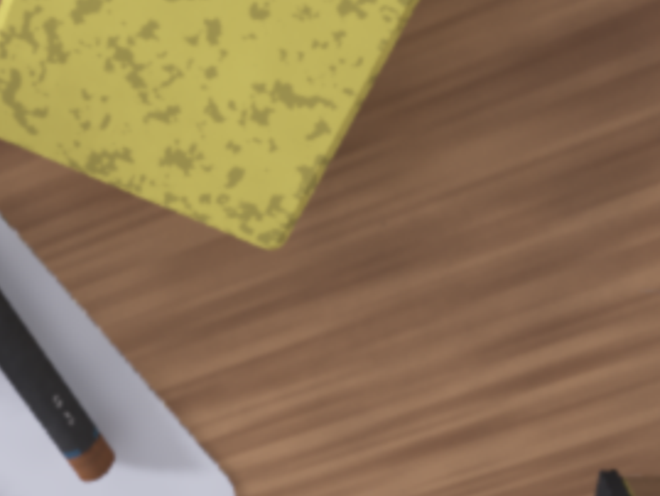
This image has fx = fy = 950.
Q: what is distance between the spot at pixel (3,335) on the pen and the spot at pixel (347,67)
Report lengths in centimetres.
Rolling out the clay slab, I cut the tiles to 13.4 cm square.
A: 11.1
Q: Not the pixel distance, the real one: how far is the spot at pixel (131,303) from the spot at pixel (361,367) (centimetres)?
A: 6.1
